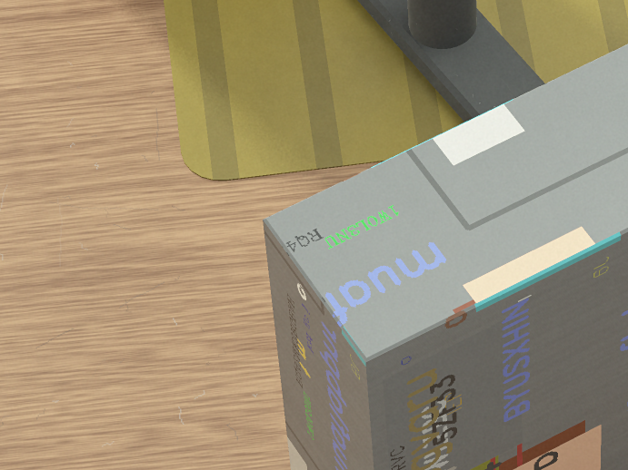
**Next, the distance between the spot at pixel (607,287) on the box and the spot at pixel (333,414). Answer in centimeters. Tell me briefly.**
roughly 9.1 cm

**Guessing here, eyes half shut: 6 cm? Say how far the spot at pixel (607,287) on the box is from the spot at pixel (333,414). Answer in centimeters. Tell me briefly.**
roughly 9.1 cm

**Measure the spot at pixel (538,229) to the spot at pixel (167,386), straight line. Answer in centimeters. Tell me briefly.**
Around 21.1 cm, point to point.

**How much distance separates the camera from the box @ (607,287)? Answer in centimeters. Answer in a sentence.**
It's about 101.3 cm away.

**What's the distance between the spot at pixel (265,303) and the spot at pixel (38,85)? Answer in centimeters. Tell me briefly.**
Roughly 13.2 cm.

